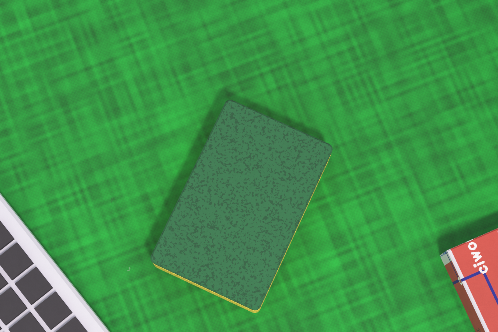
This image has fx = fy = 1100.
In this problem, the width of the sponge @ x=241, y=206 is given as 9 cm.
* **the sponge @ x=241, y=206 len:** 14 cm
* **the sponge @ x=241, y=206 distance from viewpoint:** 82.4 cm
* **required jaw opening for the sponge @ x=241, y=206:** 9 cm
